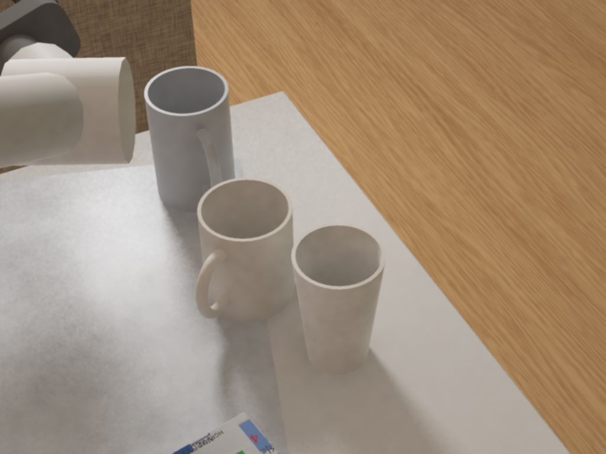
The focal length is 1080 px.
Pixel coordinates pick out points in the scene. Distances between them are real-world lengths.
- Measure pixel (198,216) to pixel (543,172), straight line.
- 123.1 cm
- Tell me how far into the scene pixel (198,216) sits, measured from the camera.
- 87.7 cm
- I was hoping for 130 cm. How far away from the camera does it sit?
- 87.7 cm
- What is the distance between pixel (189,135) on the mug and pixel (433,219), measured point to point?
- 99.7 cm
